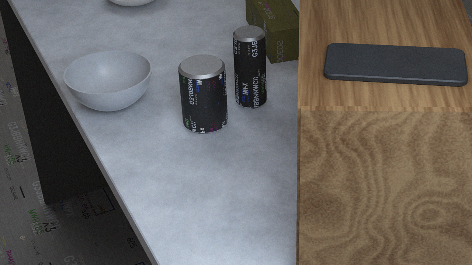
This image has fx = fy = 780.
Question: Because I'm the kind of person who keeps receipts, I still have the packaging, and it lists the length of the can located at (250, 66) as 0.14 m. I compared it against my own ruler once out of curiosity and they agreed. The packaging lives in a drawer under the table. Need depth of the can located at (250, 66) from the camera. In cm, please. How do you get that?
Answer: True size = 14.0 cm (given)
Edge pixels: (248, 25), (251, 108)
Apparent size = √((251 - 248)² + (108 - 25)²) = 83 px
Distance from the camera = focal length · true size / apparent size = 780 · 14.0 / 83 = 131.6 cm
